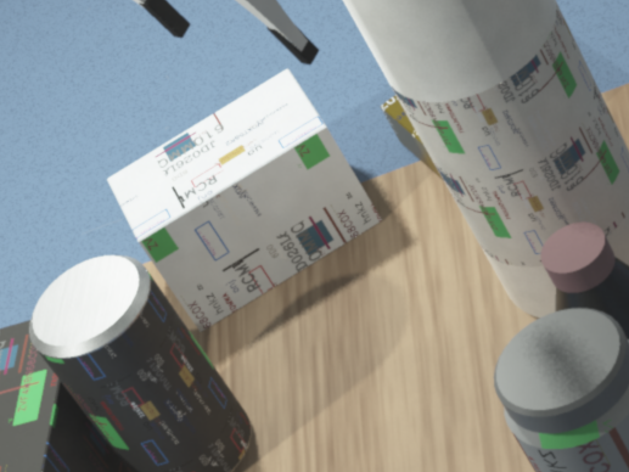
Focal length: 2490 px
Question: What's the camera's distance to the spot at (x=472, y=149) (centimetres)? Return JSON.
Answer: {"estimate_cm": 117.2}

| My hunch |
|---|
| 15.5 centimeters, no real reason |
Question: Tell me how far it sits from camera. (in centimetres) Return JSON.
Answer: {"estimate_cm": 117.2}

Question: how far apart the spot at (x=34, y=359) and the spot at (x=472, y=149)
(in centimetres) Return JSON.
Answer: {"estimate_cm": 26.4}

